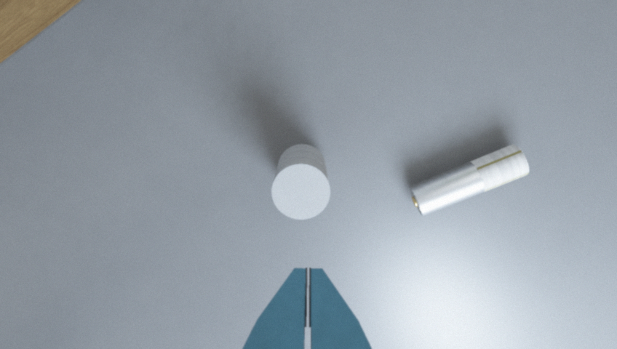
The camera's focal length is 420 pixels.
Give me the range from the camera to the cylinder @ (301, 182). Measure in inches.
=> 9
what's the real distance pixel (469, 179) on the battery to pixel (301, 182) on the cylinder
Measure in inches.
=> 4.2
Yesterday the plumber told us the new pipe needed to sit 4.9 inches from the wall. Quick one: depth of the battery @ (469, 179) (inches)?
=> 10.2
